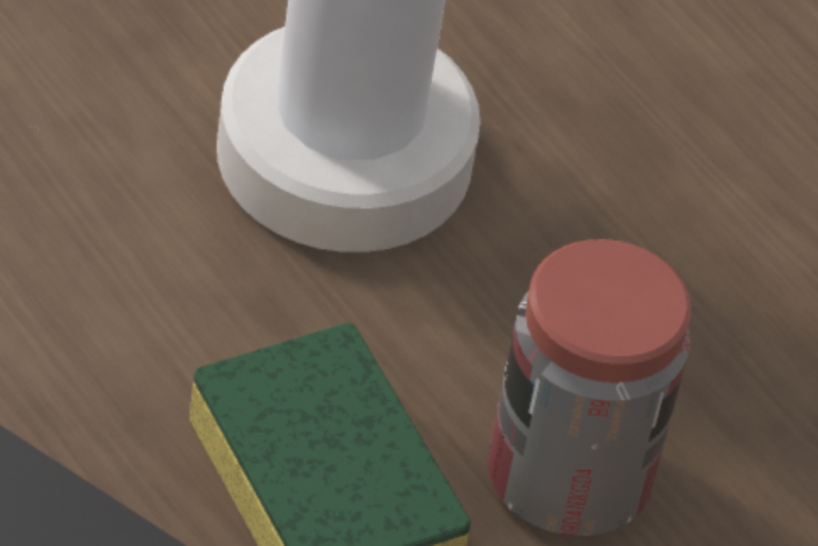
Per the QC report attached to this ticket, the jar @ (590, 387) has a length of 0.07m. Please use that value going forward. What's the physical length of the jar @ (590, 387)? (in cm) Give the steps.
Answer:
True size: about 7.0 cm (your figure)
There's nothing to calculate: the length is 7.0 cm.
